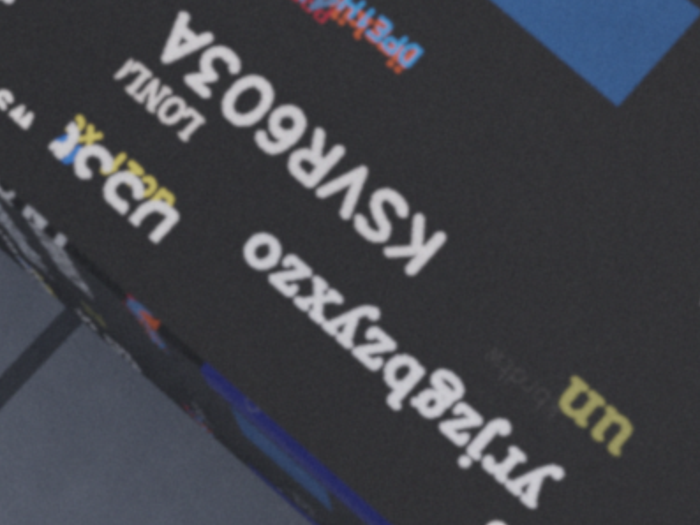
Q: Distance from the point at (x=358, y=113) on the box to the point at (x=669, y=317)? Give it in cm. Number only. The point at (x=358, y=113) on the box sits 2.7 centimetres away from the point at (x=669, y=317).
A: 2.7
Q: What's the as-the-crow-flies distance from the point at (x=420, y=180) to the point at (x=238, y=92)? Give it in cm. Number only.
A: 1.5
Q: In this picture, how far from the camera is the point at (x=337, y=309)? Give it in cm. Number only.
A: 19.7
